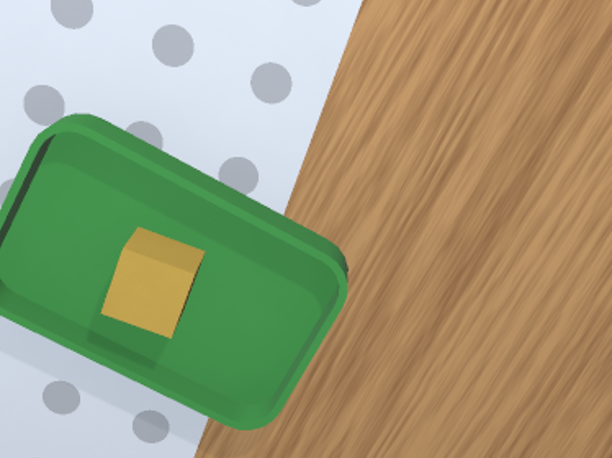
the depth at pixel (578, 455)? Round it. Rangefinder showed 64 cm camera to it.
64 cm.
